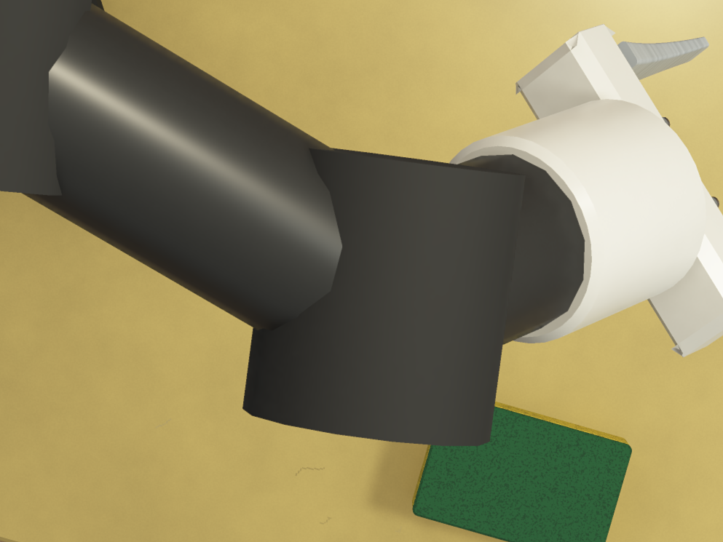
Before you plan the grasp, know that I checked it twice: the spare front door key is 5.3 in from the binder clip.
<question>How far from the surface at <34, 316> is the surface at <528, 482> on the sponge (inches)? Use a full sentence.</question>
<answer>Taking depth into account, the surface at <528, 482> on the sponge and the surface at <34, 316> are 9.4 in apart.</answer>
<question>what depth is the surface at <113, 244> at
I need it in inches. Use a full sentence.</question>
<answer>Seen from the camera, the surface at <113, 244> lies at a depth of 39 in.</answer>
